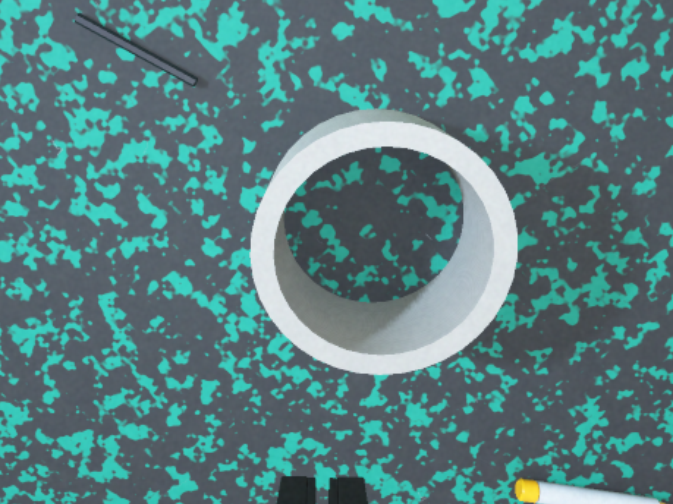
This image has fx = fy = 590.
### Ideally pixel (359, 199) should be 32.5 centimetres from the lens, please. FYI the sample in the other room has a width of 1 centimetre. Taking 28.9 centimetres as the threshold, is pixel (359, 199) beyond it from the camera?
no

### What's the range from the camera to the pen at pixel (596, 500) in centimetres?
28.5 centimetres

